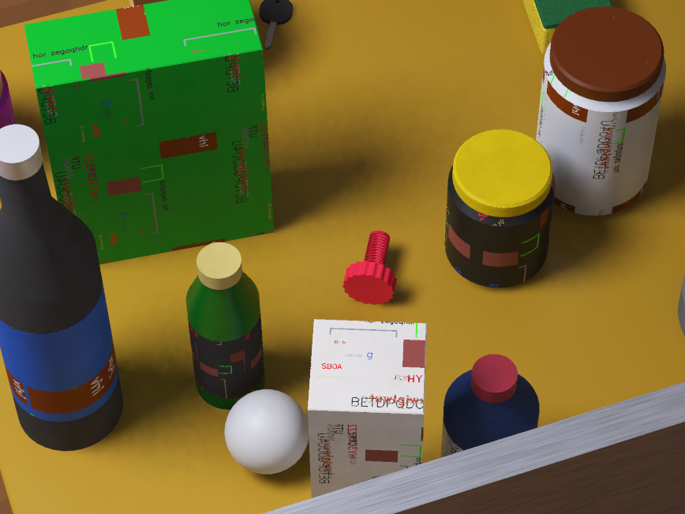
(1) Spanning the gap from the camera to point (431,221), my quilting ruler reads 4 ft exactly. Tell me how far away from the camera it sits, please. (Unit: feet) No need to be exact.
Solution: 4
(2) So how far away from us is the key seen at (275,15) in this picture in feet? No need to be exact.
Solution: 4
